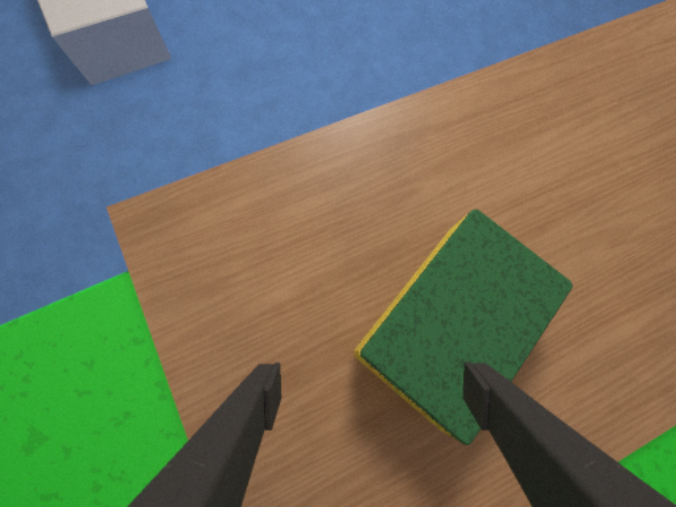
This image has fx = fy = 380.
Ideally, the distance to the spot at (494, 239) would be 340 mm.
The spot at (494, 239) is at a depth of 182 mm.
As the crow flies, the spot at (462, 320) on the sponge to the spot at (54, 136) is 1406 mm.
